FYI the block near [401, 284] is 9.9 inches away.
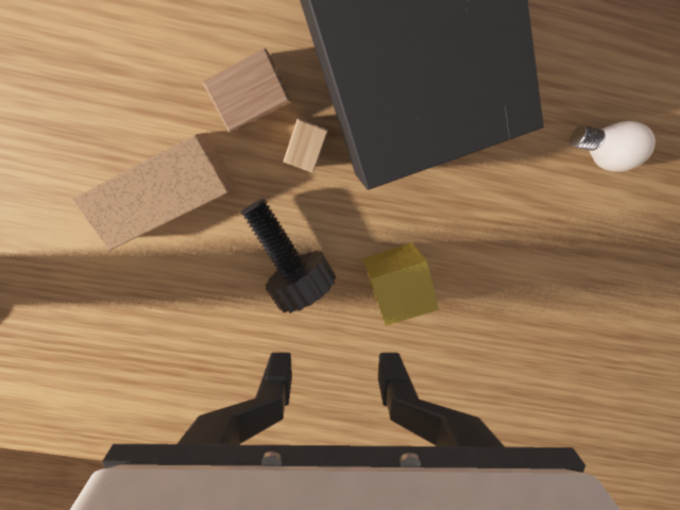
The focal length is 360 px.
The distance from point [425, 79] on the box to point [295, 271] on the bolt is 5.5 inches.
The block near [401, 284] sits 9.9 inches from the camera.
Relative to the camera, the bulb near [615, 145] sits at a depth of 9.5 inches.
